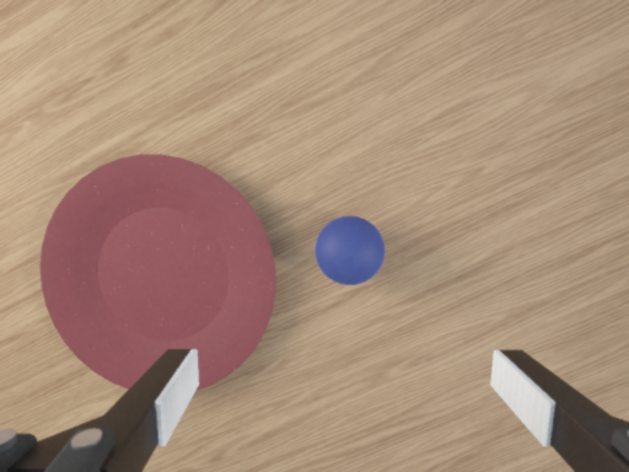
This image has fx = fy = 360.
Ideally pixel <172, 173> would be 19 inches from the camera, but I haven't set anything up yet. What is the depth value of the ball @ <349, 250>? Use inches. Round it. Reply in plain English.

Around 12 inches.

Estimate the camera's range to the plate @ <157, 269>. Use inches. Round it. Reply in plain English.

Depth: 16 inches.

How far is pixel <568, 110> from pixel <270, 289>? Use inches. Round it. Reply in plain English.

They're about 13 inches apart.

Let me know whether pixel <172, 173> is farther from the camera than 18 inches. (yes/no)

no

